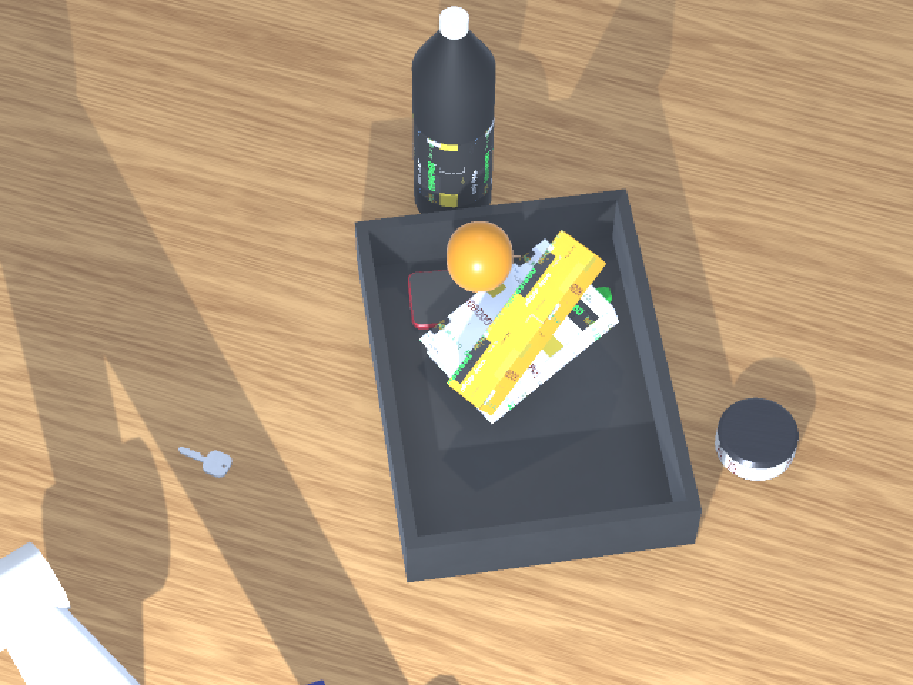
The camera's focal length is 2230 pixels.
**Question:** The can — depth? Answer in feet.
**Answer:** 7.6 ft

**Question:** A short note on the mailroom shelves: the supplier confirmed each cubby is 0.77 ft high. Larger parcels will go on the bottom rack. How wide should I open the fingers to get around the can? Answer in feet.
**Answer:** 0.3 ft

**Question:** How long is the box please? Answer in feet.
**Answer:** 0.7 ft

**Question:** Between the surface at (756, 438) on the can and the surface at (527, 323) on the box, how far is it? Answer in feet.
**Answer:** 0.9 ft

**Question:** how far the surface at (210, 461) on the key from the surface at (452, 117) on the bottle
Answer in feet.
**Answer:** 1.4 ft

